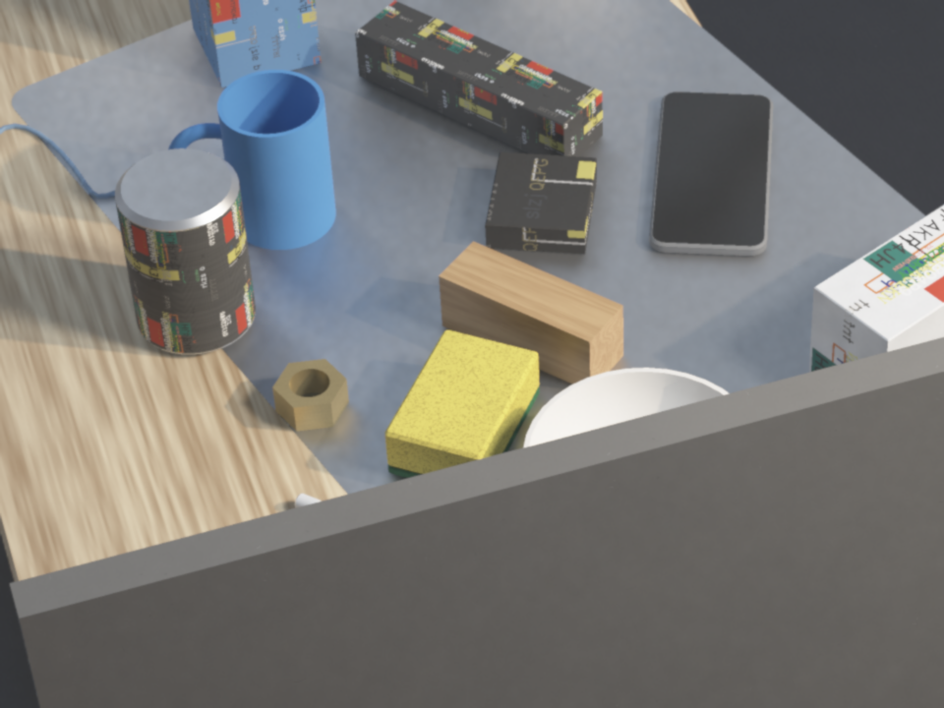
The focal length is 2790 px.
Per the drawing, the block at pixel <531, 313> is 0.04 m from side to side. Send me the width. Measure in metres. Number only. 0.04
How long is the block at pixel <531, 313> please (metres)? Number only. 0.1
